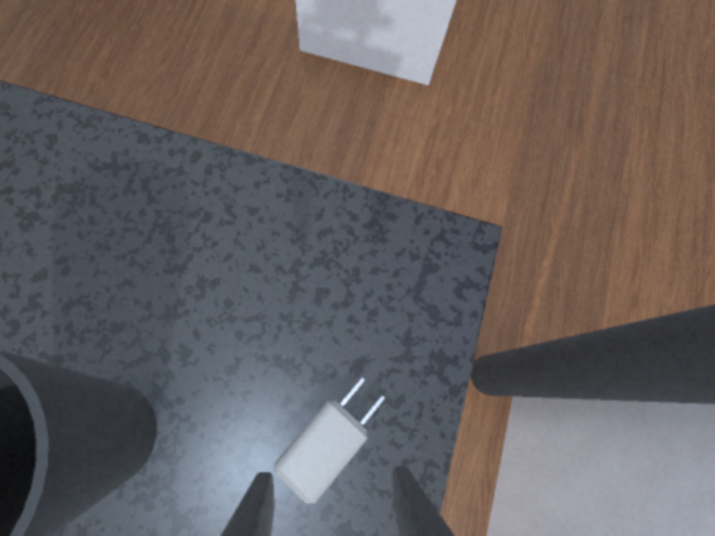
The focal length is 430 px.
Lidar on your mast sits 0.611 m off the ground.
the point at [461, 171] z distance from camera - 1.112 m
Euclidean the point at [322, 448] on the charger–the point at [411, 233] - 0.123 m
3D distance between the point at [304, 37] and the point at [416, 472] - 1.18 m
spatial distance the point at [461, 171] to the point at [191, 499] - 1.038 m
